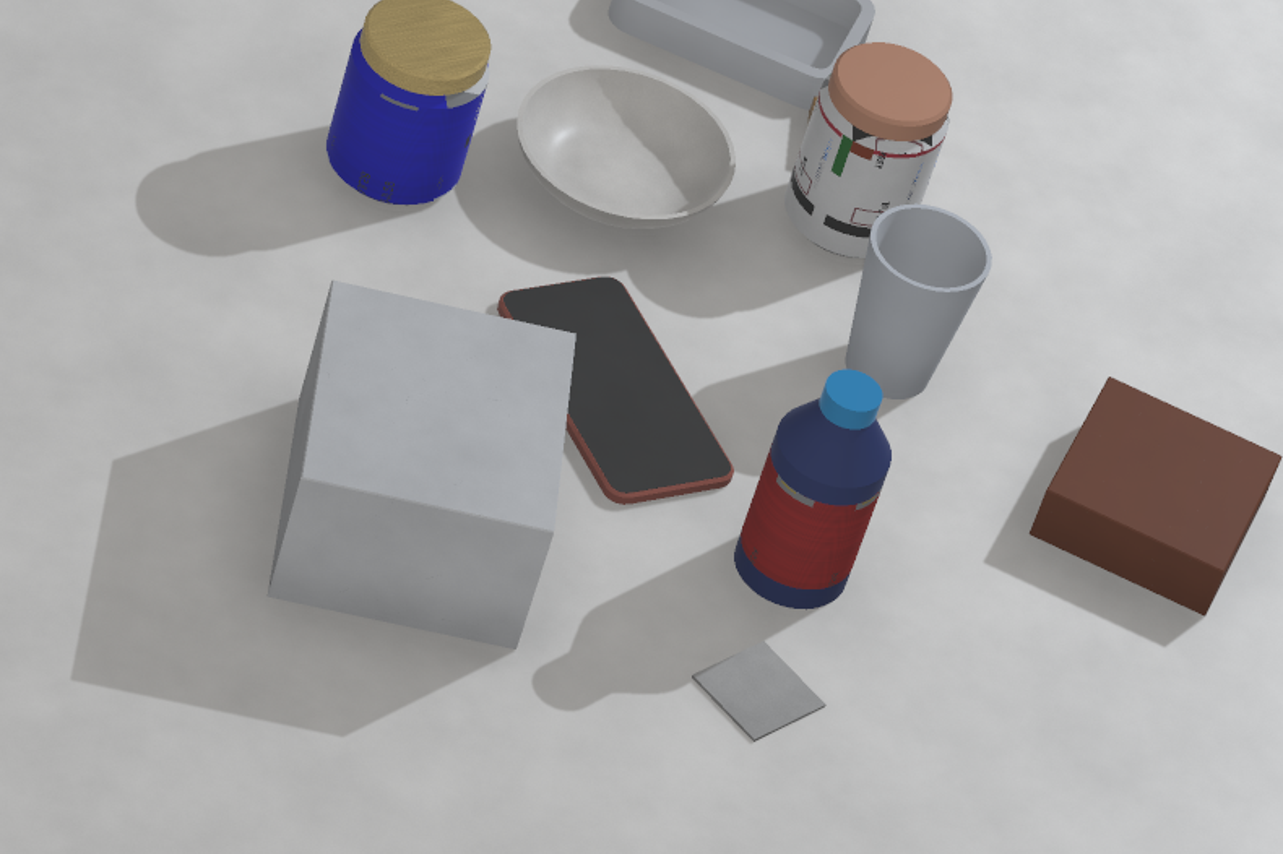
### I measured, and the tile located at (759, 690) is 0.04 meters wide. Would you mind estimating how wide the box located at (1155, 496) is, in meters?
0.09

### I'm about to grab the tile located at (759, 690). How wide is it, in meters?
0.04

